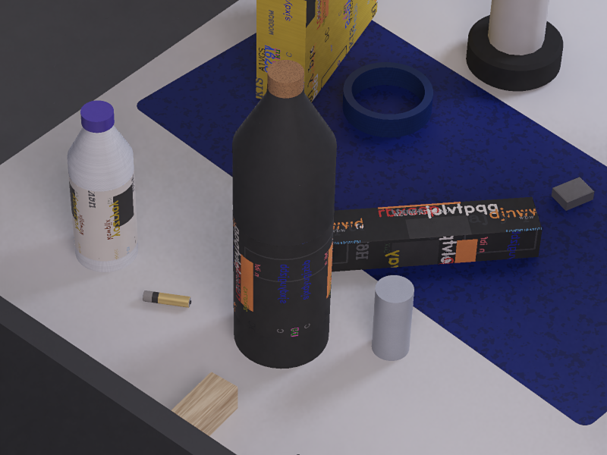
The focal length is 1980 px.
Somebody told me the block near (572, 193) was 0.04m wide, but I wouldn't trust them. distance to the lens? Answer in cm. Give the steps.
True span ≈ 3.6 cm
Endpoints: (556, 200), (589, 187)
Apparent span = sqrt((589 - 556)^2 + (200 - 187)^2) = 35 px
Depth = focal length * true span / apparent span = 1980 * 3.6 / 35 = 203.7 cm
